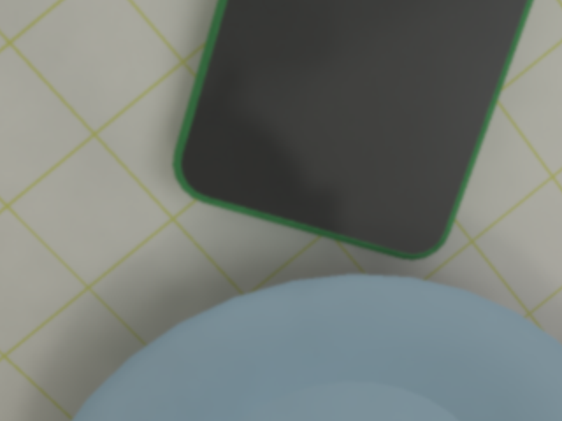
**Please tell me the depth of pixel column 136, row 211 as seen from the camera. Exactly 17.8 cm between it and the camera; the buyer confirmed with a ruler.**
17.8 cm.

